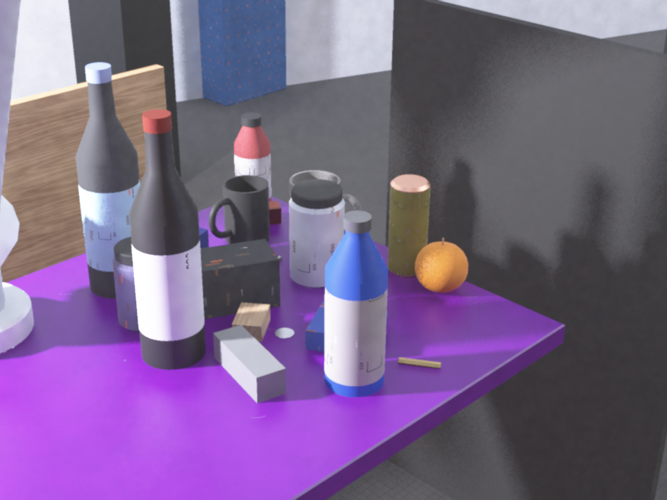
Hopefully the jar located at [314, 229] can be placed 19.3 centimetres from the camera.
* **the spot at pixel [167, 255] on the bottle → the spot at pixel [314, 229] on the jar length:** 25.4 centimetres
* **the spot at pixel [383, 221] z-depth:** 326.6 centimetres
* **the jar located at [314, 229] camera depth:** 135.8 centimetres
